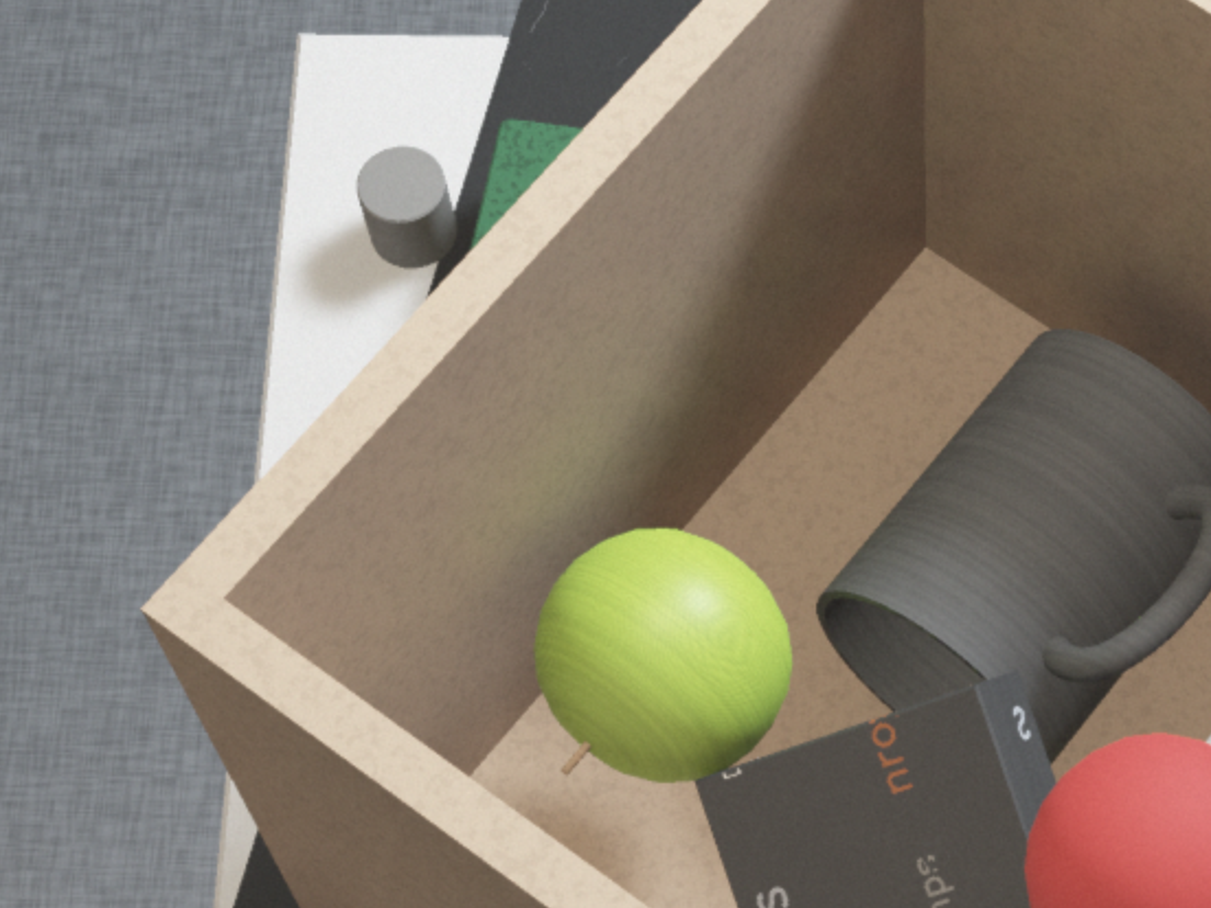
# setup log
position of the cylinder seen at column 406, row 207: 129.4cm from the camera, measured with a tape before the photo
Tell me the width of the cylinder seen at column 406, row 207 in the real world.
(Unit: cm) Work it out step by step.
Depth: about 129.4 cm, as given
Opposite edges: (364, 219), (448, 195)
Size in the image = sqrt((448 - 364)^2 + (219 - 195)^2) = 87 px
Focal length: about 3440 px
Real size = depth * size in the image / focal length = 129.4 * 87 / 3440 = 3.3 cm
